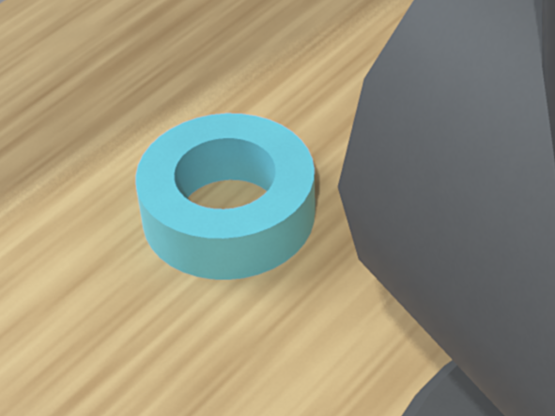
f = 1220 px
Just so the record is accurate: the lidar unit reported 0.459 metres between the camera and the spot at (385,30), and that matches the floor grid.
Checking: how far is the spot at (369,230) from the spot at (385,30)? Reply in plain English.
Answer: It comes to 0.251 metres.
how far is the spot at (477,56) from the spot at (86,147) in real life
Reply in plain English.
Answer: It comes to 0.248 metres.
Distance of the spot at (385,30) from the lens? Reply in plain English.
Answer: Depth: 0.459 metres.
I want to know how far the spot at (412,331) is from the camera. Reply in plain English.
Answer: The camera is 0.359 metres from the spot at (412,331).
